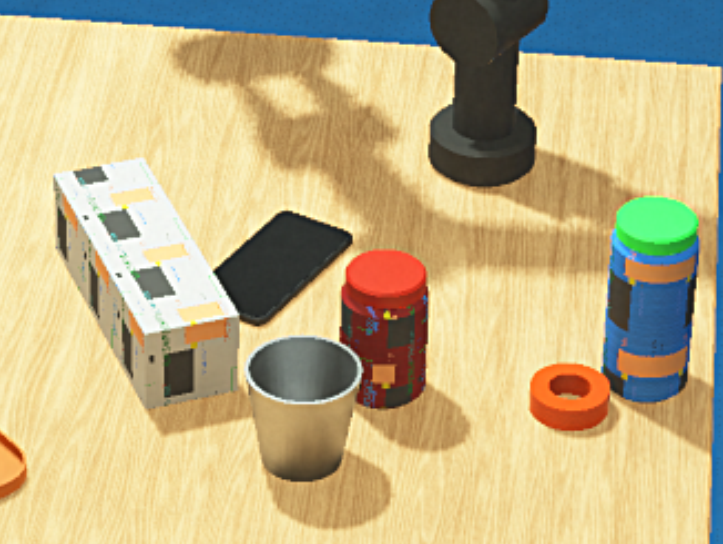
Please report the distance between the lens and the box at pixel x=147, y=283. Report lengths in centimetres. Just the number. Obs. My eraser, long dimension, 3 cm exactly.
278
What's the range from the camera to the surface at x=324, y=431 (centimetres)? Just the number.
267
